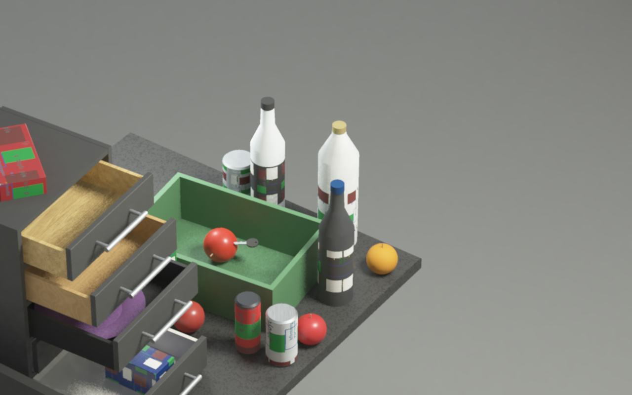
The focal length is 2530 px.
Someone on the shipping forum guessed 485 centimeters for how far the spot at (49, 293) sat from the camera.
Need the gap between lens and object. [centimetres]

491 centimetres

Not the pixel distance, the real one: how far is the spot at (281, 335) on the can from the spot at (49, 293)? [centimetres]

54 centimetres

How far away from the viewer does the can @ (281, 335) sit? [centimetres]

519 centimetres

